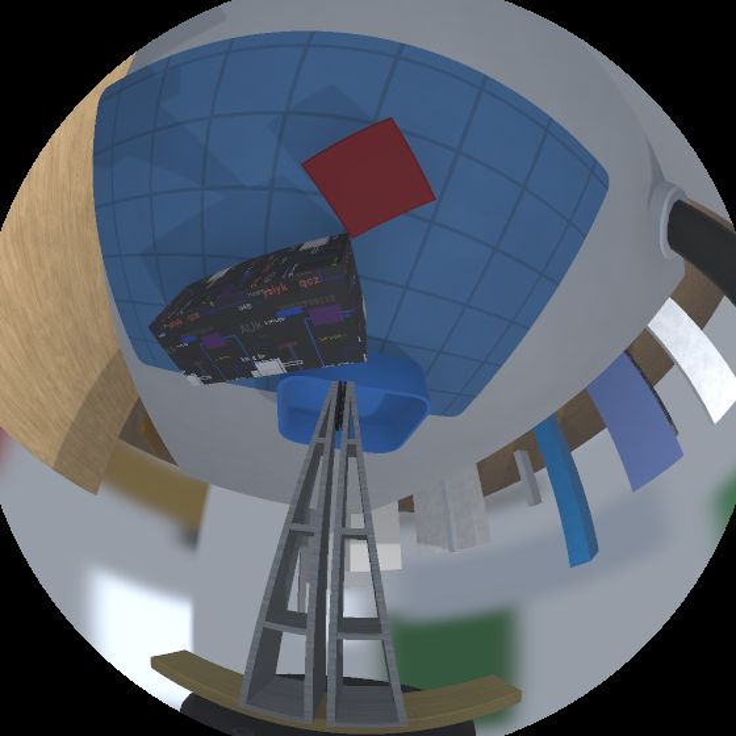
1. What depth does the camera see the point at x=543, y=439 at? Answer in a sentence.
The point at x=543, y=439 sits about 1539 millimetres away.
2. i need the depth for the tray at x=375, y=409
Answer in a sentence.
The camera is 285 millimetres from the tray at x=375, y=409.
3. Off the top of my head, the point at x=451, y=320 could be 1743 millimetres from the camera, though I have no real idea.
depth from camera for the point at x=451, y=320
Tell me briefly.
Close to 198 millimetres.
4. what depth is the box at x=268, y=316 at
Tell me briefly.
Looks like 123 millimetres.
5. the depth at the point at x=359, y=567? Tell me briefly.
1405 millimetres or so.
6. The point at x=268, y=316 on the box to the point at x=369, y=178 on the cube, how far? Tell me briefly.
Just about 87 millimetres.
